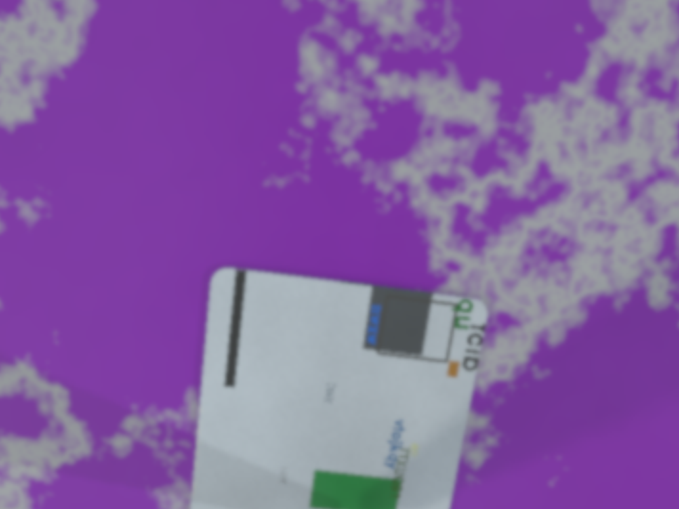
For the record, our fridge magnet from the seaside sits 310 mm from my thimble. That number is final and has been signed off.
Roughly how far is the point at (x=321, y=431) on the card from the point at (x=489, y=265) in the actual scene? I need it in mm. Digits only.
48

